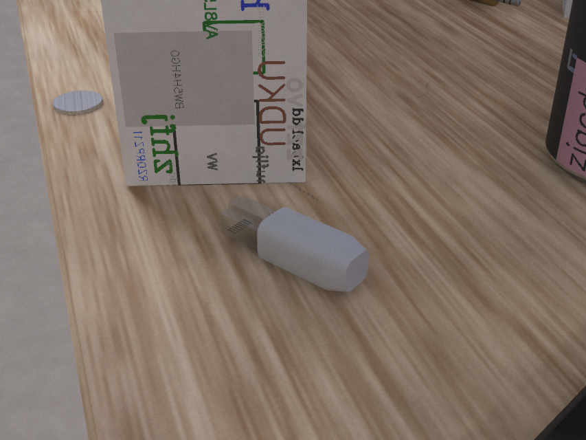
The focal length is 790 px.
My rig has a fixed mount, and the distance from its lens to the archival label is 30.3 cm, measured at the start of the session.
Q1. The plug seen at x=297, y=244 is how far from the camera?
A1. 21.2 cm

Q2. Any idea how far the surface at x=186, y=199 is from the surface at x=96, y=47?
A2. 15 cm

